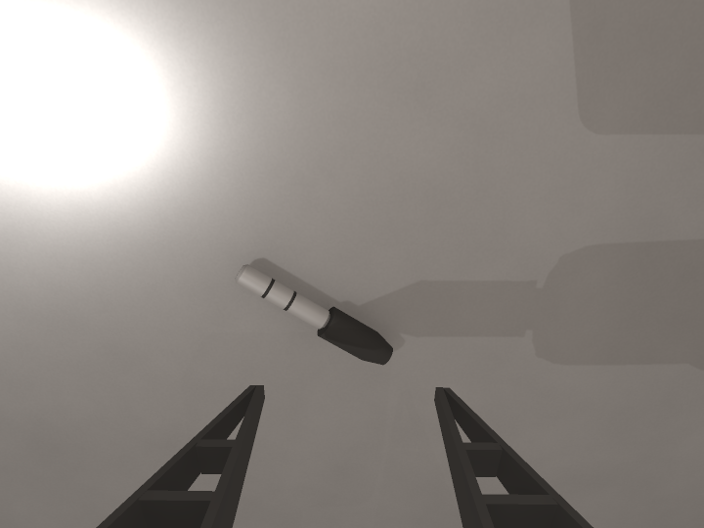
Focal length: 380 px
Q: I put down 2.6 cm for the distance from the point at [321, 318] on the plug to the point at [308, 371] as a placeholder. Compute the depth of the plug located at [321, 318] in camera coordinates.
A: Roughly 11.3 cm
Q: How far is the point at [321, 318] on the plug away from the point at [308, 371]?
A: Roughly 2.8 cm
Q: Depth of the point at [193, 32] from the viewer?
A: Roughly 8.9 cm
